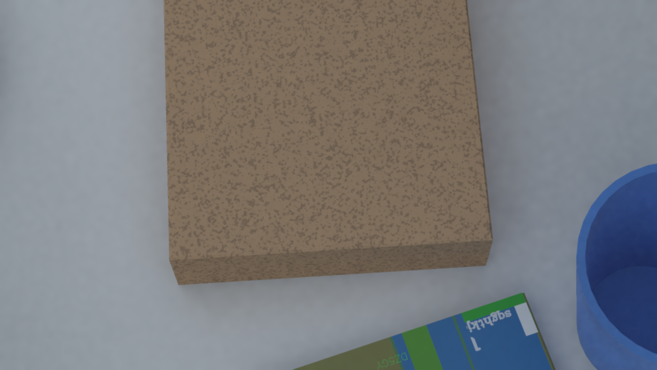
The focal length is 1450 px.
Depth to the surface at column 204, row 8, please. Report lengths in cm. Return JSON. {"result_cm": 59}
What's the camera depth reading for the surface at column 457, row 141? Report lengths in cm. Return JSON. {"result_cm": 56.7}
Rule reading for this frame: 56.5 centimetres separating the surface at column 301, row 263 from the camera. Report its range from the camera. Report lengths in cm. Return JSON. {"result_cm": 56.5}
